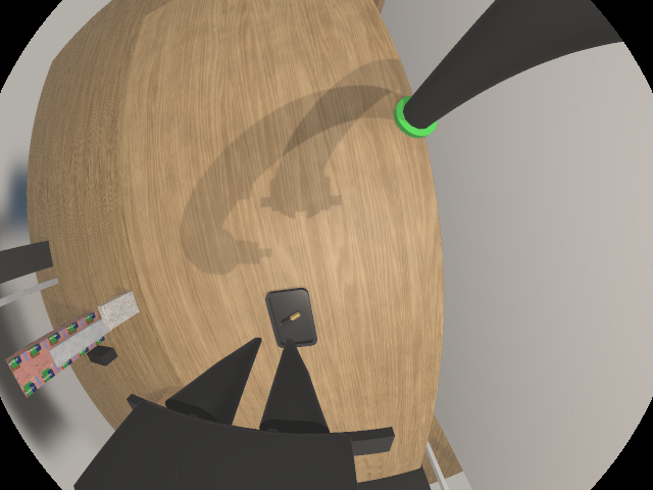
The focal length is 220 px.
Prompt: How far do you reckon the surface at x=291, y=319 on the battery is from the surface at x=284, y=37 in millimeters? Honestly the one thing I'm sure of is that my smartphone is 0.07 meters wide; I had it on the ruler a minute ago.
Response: 617

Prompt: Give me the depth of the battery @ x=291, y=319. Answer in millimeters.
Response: 423

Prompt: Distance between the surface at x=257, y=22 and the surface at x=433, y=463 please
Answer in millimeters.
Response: 2851

